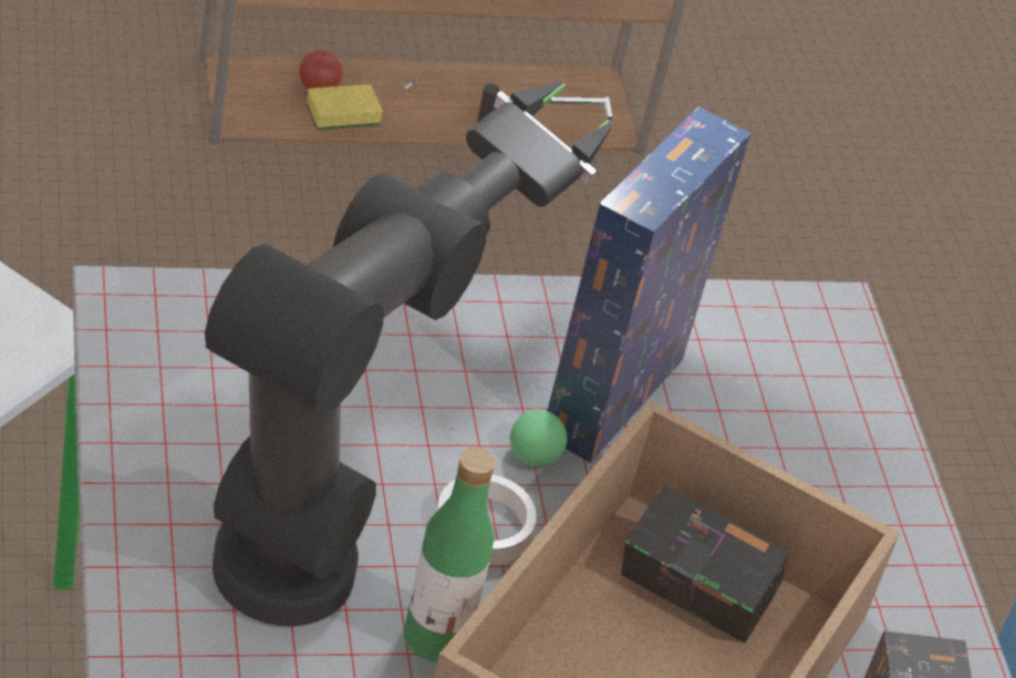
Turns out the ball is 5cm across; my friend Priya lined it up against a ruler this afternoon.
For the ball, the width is 5cm.
